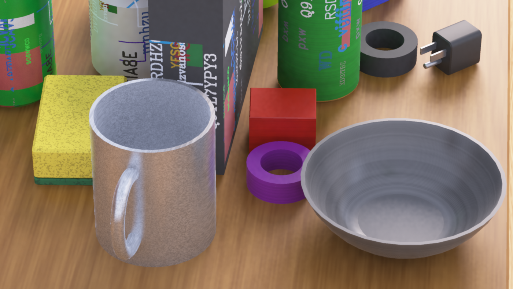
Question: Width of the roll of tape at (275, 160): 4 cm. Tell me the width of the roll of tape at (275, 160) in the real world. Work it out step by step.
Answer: Real size = 4.0 cm (as stated)
So the width is 4.0 cm.
